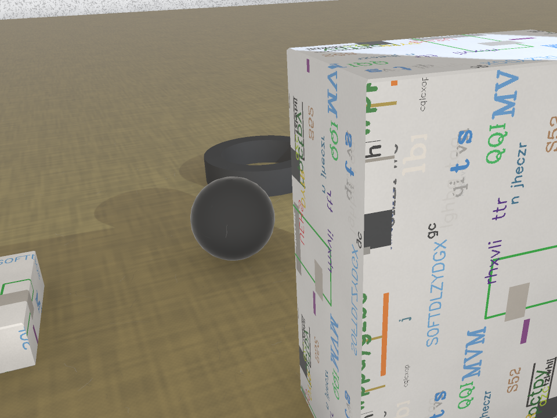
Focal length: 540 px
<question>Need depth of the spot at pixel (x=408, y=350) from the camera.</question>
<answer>172mm</answer>
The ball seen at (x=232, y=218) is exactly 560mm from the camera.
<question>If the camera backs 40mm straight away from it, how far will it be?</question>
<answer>600mm</answer>
